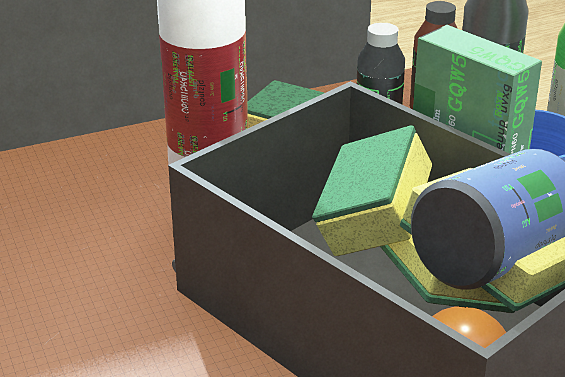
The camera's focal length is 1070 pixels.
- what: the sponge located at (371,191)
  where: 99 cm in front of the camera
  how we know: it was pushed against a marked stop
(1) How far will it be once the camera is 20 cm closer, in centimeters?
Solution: 79 cm.
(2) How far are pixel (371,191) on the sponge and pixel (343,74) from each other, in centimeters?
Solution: About 93 cm.
